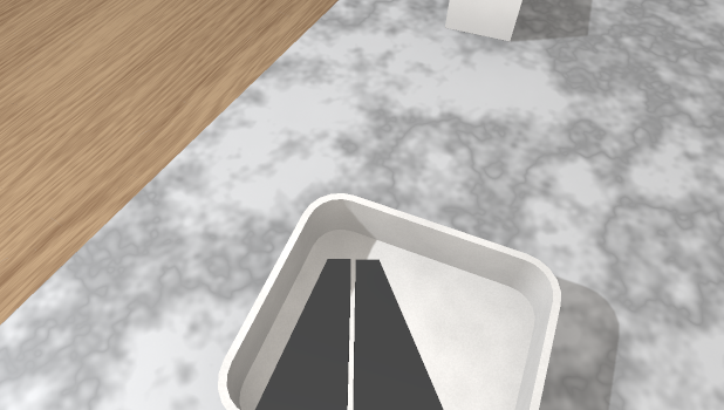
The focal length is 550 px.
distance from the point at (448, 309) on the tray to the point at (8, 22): 153.8 cm
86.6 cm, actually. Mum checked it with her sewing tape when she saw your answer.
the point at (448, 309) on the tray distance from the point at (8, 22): 86.6 cm
